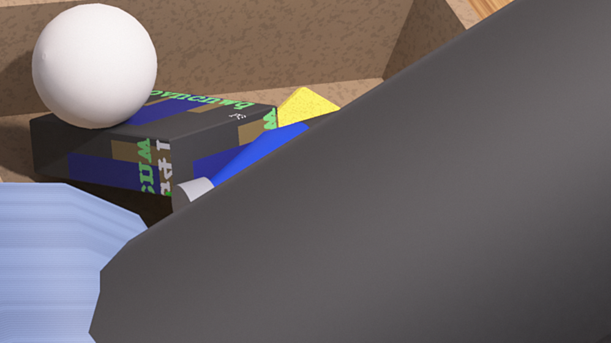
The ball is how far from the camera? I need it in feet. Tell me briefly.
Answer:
Roughly 4 feet from the viewpoint.
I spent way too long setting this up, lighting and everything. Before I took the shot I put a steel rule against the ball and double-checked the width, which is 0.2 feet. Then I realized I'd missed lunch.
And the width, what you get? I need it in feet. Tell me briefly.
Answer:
0.2 feet, as you mentioned.
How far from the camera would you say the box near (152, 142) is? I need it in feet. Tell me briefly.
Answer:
Depth: 4.4 feet.
